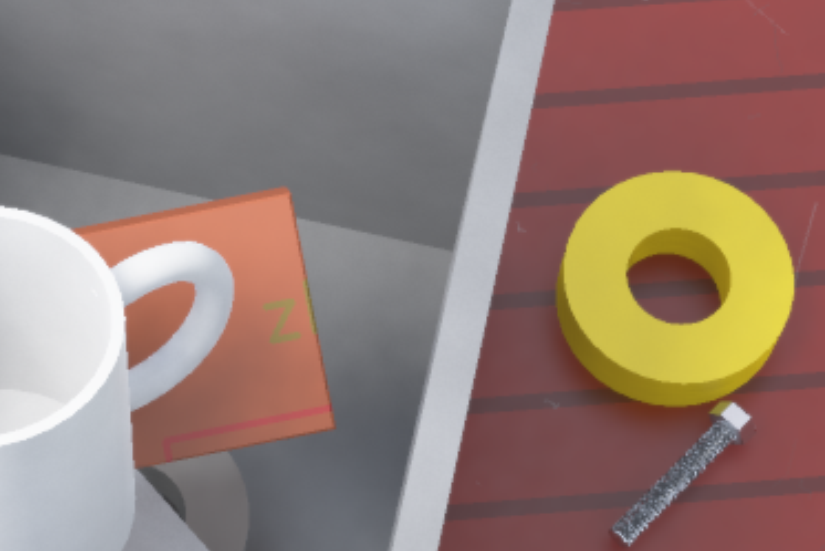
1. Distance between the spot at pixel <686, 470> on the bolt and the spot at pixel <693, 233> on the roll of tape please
The 3D distance between the spot at pixel <686, 470> on the bolt and the spot at pixel <693, 233> on the roll of tape comes to 7.5 centimeters.
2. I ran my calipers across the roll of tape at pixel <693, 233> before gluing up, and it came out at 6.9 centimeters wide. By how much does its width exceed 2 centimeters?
Going by the figure you gave, it's 4.9 centimeters.
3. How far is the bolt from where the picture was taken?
The camera sees the bolt at a depth of 98 centimeters.
